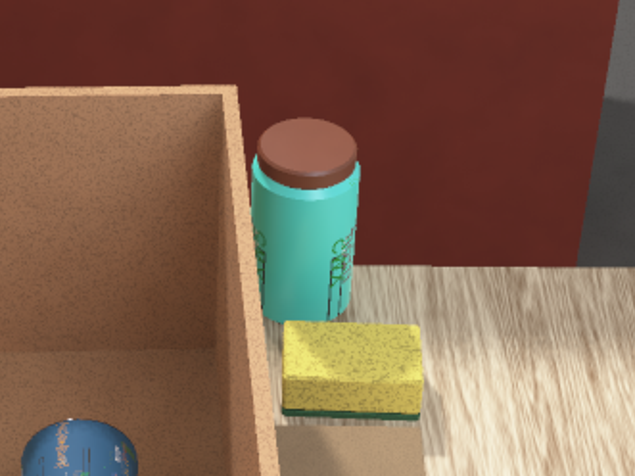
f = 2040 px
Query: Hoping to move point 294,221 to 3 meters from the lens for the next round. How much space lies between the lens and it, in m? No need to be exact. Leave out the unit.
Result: 1.4
